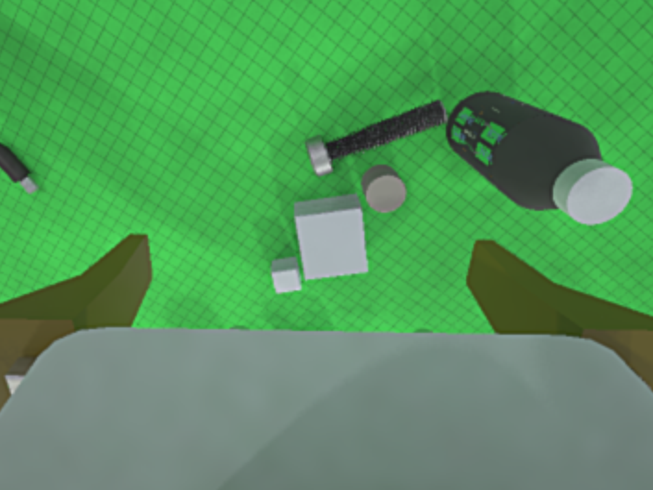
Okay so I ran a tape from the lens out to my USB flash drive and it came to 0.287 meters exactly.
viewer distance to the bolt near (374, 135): 0.334 meters
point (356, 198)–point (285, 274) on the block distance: 0.089 meters
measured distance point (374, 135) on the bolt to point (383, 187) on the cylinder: 0.041 meters
